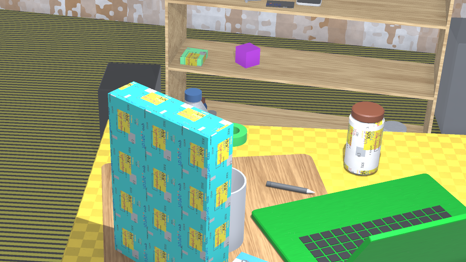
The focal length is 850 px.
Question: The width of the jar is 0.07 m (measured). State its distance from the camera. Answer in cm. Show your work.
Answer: Physical size ≈ 7.0 cm (given)
Opposite edges: (347, 136), (381, 140)
Size in the image = √((381 − 347)² + (140 − 136)²) = 34 px
Distance = focal length × physical size ÷ size in the image = 850 × 7.0 ÷ 34 = 175.0 cm
